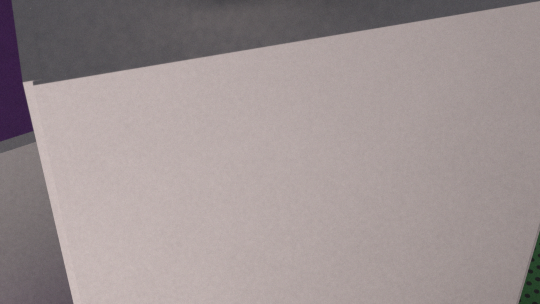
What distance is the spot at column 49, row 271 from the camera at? 122.4 centimetres.
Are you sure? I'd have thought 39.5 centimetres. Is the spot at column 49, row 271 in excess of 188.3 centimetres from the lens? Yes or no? No.
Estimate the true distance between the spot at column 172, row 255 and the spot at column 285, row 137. 11.1 centimetres.
